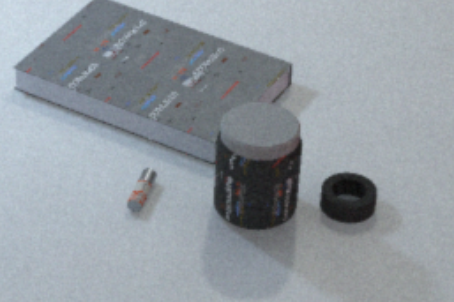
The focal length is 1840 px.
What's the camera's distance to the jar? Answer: Around 161 centimetres.
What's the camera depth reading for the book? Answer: Around 179 centimetres.
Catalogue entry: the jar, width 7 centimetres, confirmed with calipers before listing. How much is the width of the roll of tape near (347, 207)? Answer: Around 4 centimetres.
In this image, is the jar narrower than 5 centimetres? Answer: No.
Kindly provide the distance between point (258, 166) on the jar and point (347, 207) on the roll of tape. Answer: Around 10 centimetres.
